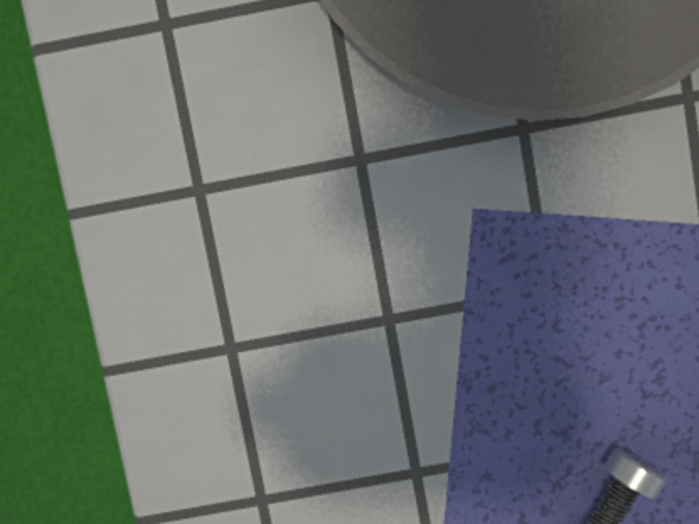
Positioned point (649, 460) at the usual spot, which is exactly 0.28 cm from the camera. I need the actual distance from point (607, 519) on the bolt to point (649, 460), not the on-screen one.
0.028 meters
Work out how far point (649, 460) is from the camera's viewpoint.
That 0.28 cm doesn't fit this picture. I'd estimate 0.276 meters.
